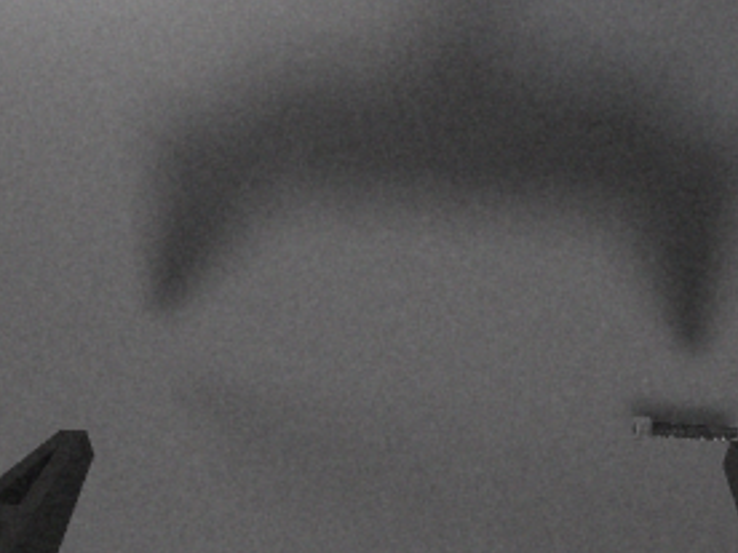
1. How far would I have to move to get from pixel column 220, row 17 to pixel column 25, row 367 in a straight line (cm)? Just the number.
8.4
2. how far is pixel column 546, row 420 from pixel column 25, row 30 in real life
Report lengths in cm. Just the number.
11.2
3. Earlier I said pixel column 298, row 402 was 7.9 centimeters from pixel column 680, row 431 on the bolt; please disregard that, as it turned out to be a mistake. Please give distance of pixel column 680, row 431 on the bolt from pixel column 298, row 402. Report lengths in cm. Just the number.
7.3
